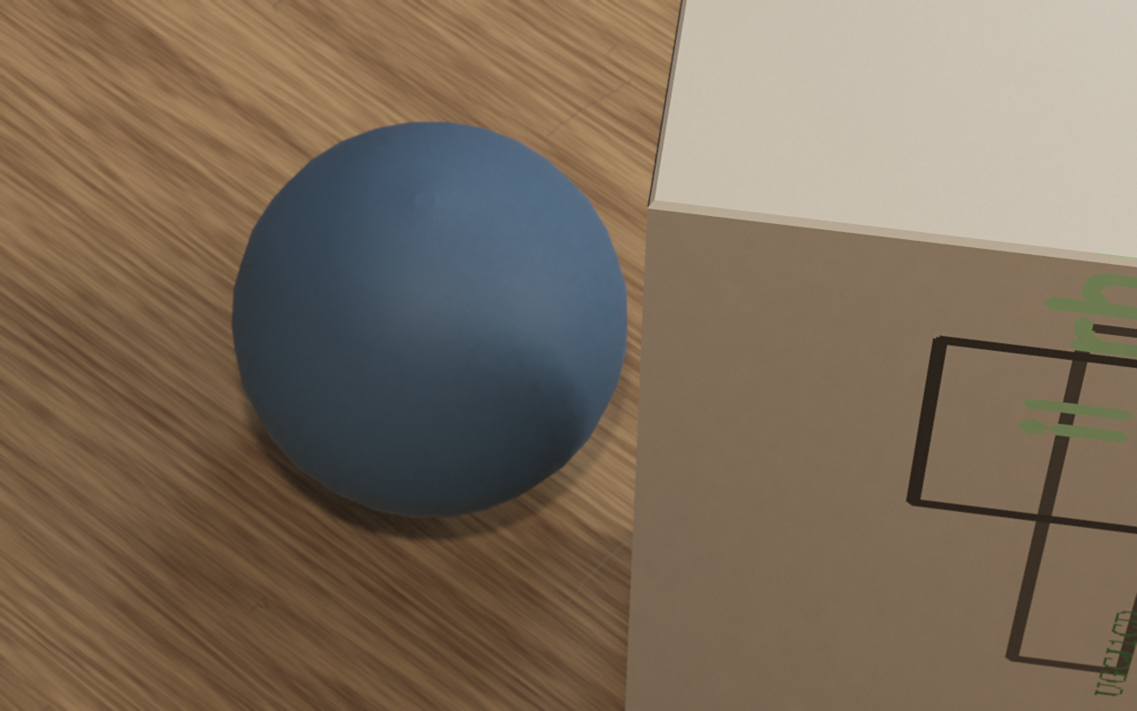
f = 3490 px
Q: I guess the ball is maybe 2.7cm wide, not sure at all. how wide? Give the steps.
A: Depth ≈ 57.7 cm
Edges: (232, 319), (626, 319)
Size in pixels = 626 − 232 = 394 px
Actual size = depth × size in pixels / focal length = 57.7 × 394 / 3490 = 6.5 cm
